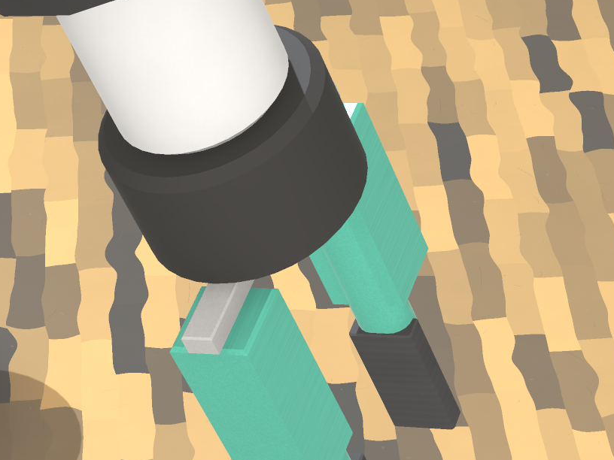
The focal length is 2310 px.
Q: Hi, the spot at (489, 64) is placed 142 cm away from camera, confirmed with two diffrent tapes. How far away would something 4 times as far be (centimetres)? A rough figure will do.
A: 568 cm.
